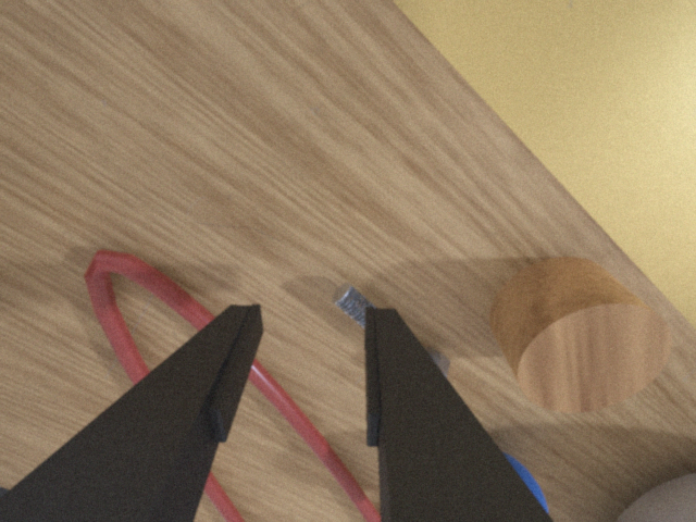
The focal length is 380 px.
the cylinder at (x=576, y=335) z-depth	100 mm
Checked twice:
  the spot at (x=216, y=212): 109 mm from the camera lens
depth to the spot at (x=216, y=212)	109 mm
